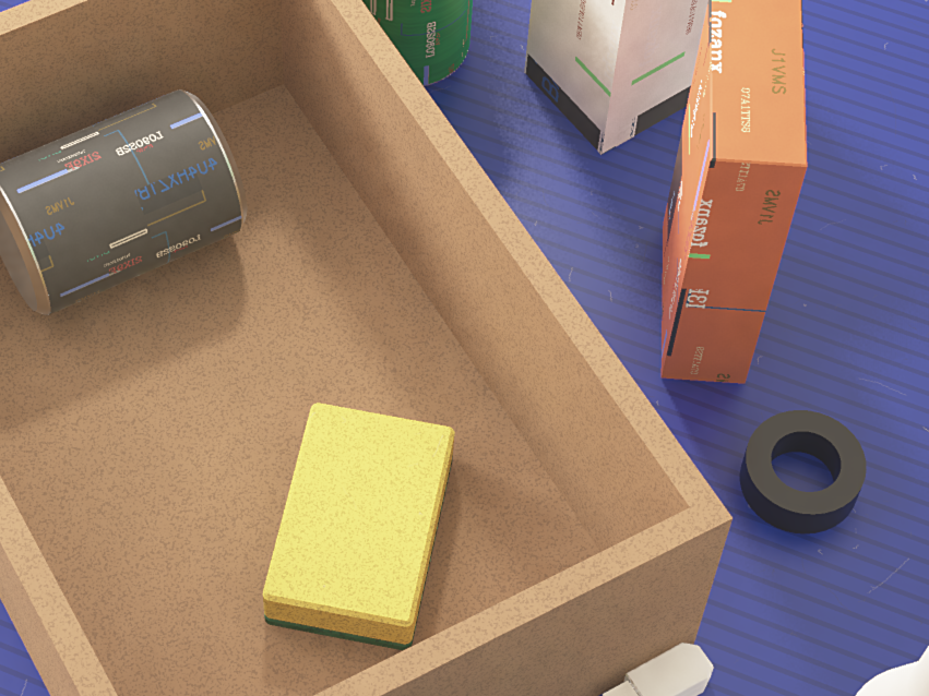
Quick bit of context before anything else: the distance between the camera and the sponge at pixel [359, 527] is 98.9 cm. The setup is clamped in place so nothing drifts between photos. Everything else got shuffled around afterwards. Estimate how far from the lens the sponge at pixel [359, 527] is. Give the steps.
Distance = 98.9 cm, as given
There's nothing to calculate: the depth is 98.9 cm.
